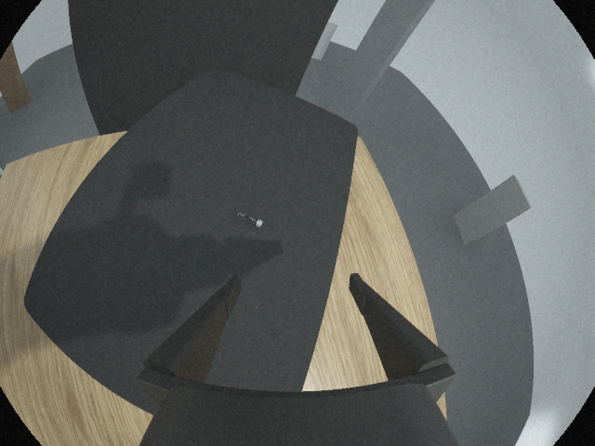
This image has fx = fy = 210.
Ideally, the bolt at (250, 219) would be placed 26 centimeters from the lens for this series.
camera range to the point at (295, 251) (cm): 20.6
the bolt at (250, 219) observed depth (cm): 19.9
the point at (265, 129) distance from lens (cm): 26.9
